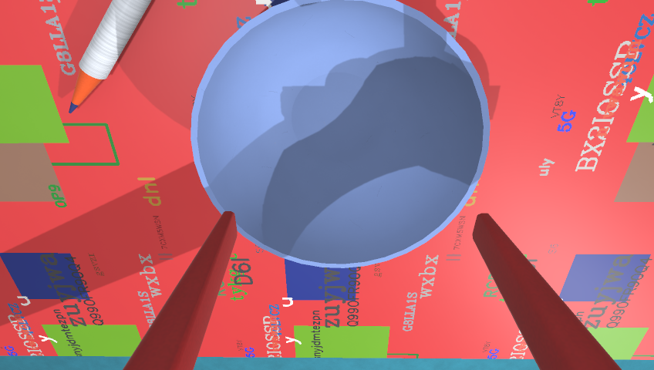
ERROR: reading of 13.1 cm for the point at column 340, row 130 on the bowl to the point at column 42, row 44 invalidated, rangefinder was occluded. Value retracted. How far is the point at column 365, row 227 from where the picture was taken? Roughly 22.9 cm.
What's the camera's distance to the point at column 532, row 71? Close to 21.4 cm.
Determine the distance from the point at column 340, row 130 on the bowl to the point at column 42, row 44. I'd say 17.2 cm.
